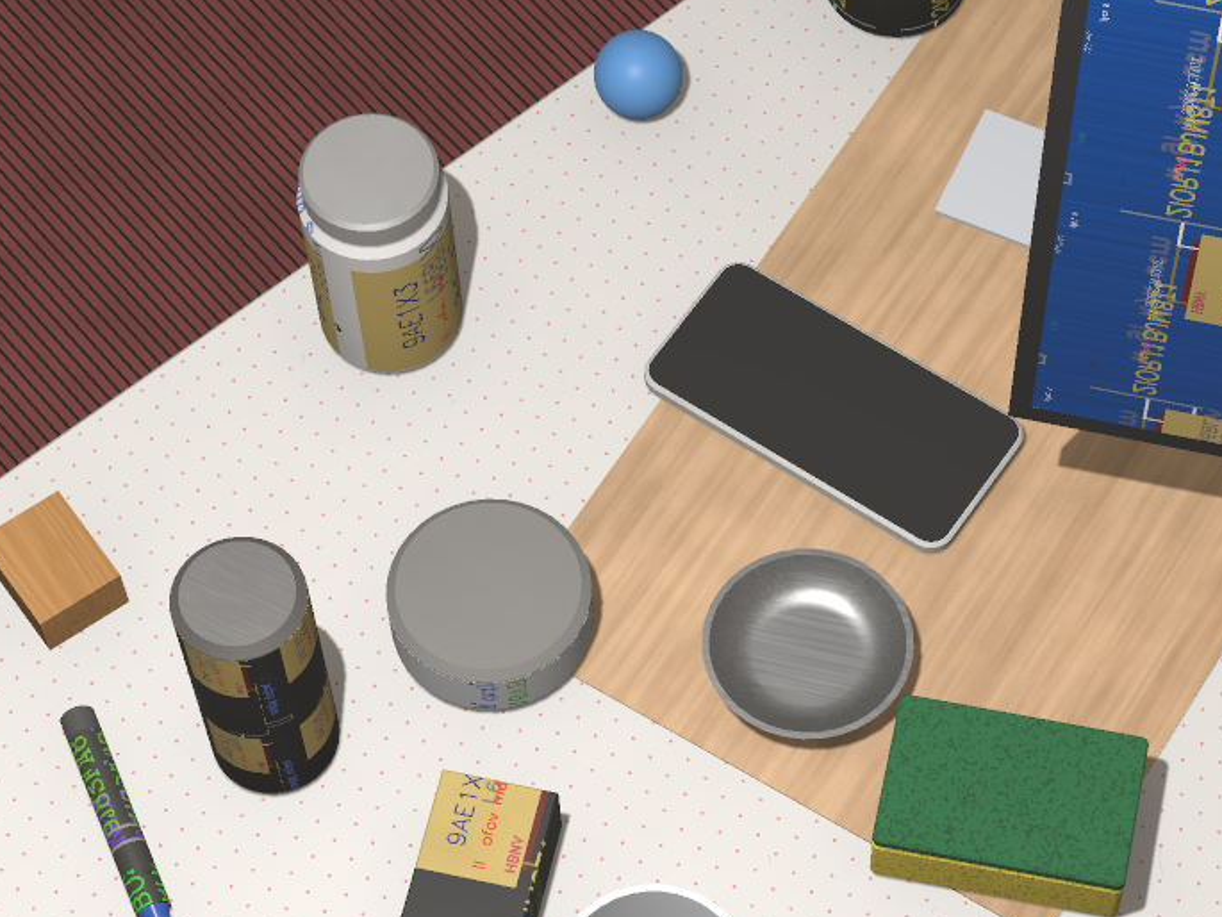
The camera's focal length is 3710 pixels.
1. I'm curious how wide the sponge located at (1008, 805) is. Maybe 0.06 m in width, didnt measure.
approx. 0.1 m
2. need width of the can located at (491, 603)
approx. 0.08 m
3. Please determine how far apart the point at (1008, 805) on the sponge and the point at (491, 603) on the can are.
approx. 0.23 m
